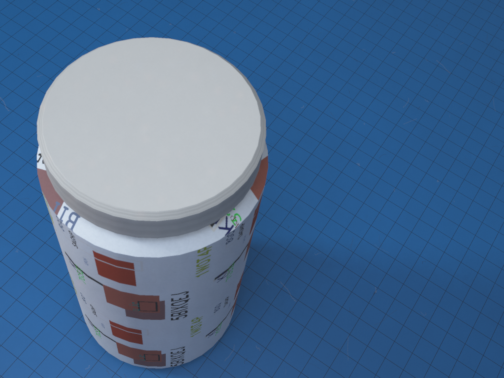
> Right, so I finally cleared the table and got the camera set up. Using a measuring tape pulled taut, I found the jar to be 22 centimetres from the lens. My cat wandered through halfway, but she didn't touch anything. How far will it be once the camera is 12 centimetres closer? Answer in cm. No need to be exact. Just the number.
10
